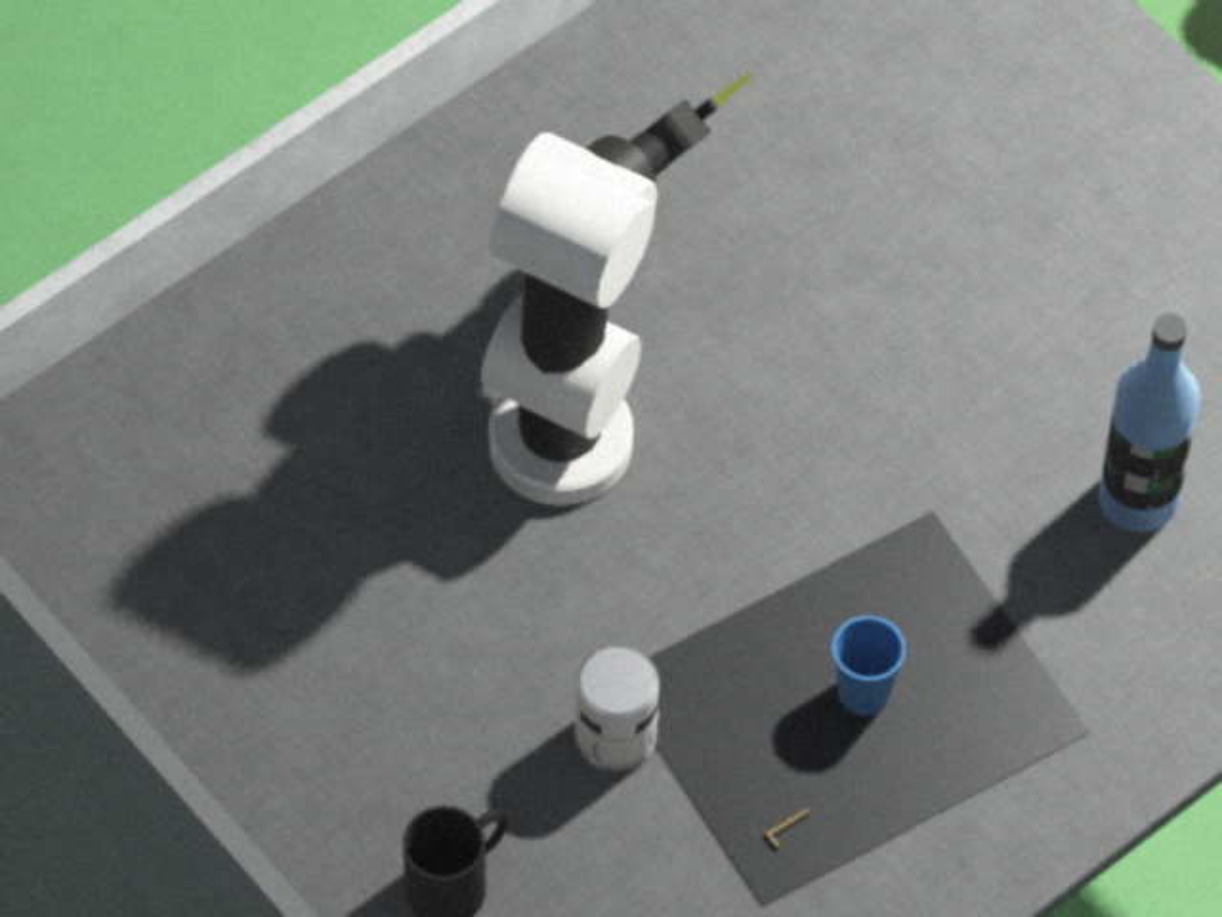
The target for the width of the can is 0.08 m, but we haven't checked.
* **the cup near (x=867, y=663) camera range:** 5.06 m
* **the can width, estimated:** 0.07 m
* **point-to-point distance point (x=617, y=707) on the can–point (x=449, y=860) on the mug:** 0.21 m
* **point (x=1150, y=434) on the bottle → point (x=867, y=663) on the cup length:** 0.33 m
